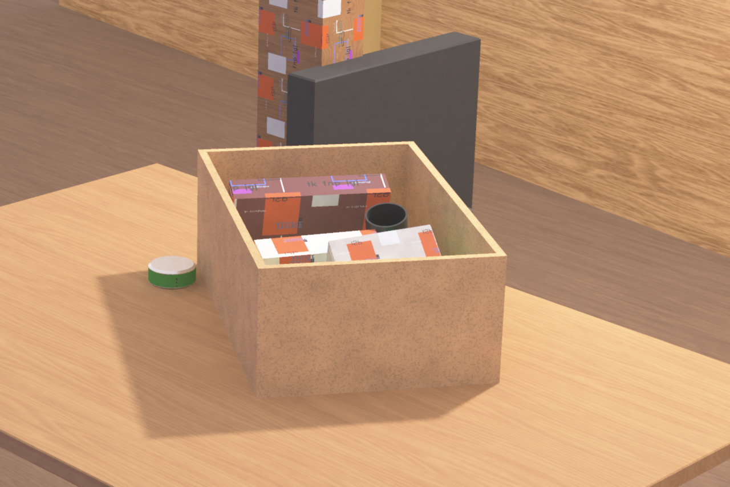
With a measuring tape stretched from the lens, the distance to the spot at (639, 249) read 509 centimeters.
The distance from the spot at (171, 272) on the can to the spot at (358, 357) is 43 centimeters.
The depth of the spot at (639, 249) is 509 centimeters.
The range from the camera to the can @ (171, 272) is 309 centimeters.
